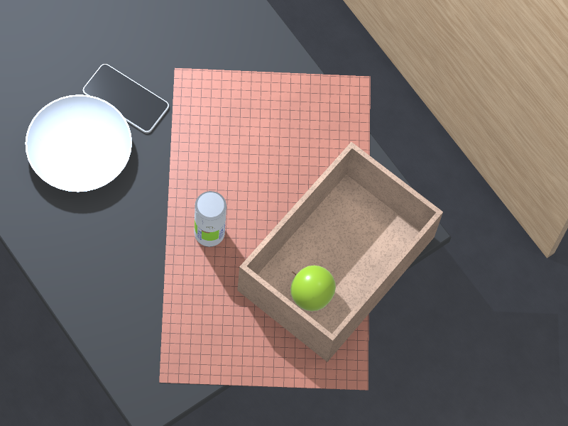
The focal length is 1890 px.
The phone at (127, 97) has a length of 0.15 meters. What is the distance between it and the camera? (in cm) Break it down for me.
Physical size = 15.0 cm (given)
Edge pixels: (92, 76), (159, 119)
Size in pixels = sqrt((159 - 92)**2 + (119 - 76)**2) = 80 px
Depth = focal length * physical size / size in pixels = 1890 * 15.0 / 80 = 354.4 cm
